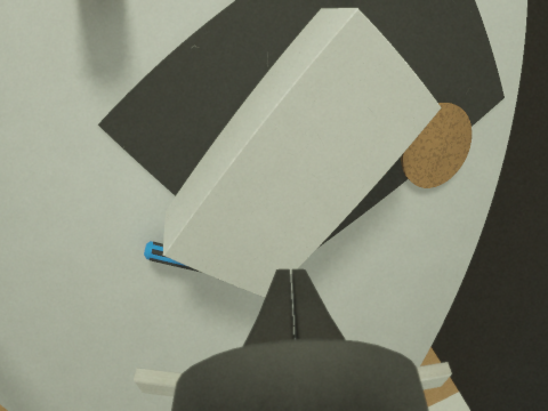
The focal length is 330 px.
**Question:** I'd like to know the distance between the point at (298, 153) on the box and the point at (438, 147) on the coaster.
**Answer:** Approx. 17.3 cm.

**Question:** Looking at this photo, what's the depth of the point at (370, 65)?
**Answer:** Approx. 17.7 cm.

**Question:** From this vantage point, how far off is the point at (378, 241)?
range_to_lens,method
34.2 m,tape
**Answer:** Roughly 34.2 cm. The 34.2 m figure must have the wrong number or unit.

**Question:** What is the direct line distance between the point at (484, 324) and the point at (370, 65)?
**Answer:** Approx. 77.4 cm.

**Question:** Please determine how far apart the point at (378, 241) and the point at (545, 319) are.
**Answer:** Approx. 48.9 cm.

